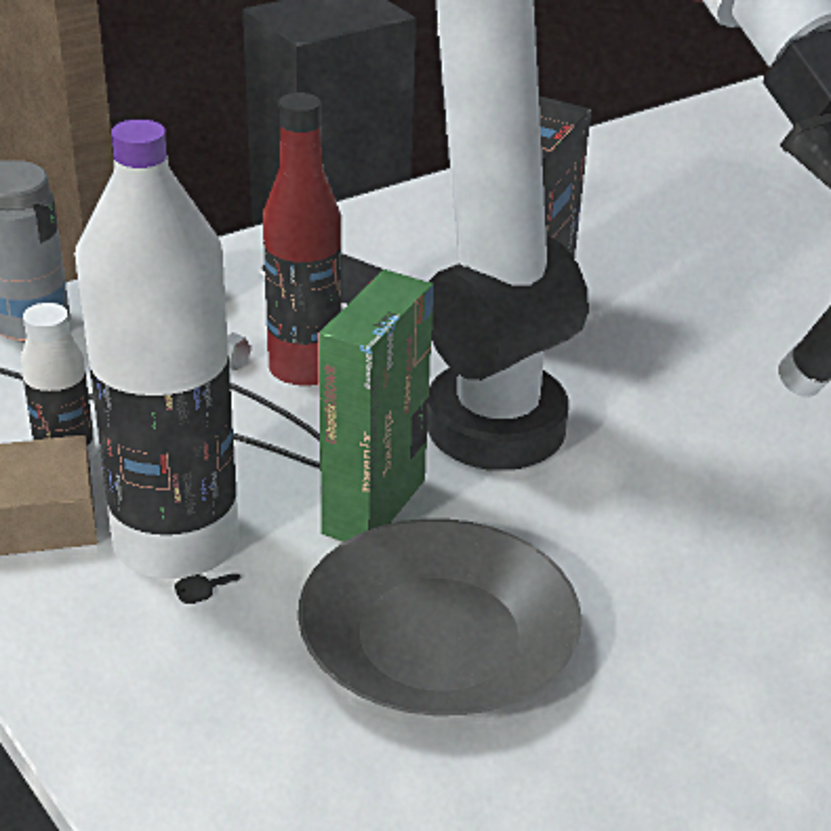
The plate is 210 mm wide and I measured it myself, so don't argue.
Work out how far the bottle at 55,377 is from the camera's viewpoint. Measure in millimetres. 1220 mm
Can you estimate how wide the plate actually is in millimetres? 210 mm
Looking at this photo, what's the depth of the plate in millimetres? 1168 mm
